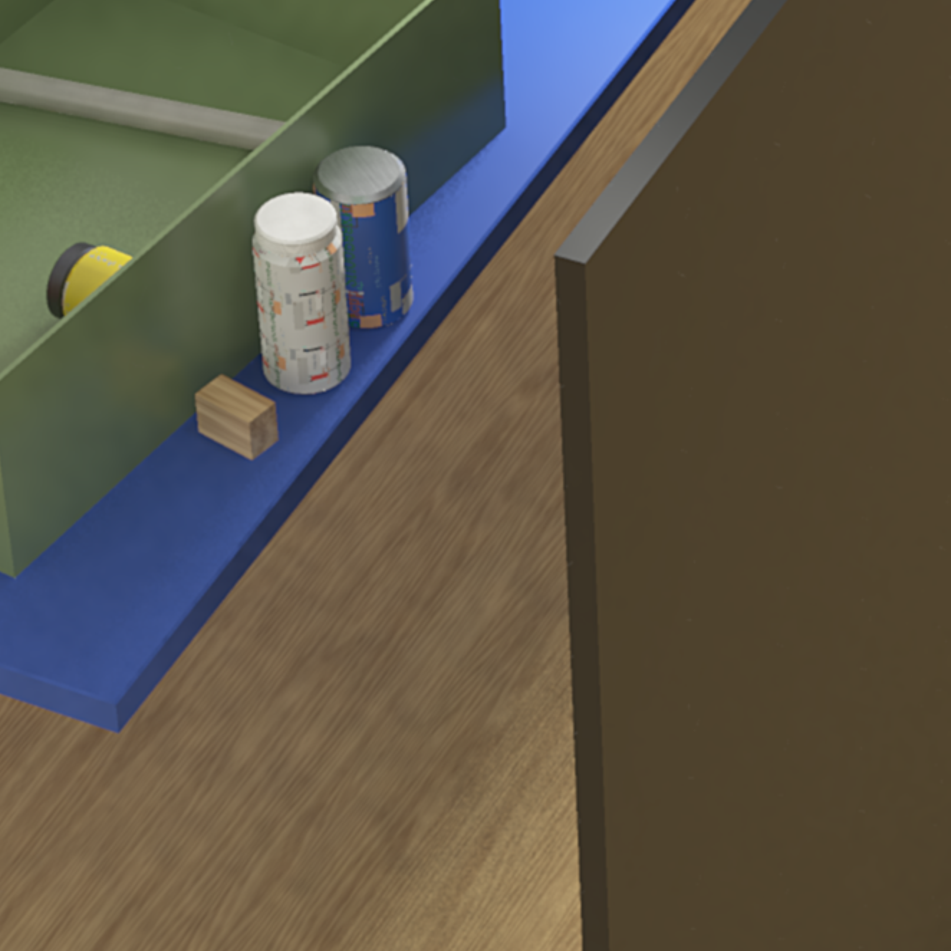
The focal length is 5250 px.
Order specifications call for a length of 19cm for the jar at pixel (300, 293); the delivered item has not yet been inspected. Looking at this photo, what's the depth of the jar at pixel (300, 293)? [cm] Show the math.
True size ≈ 14.7 cm
Opposite edges: (293, 194), (308, 393)
Size in pixels = sqrt((308 - 293)^2 + (393 - 194)^2) = 200 px
Distance from the camera = focal length * true size / size in pixels = 5250 * 14.7 / 200 = 385.9 cm
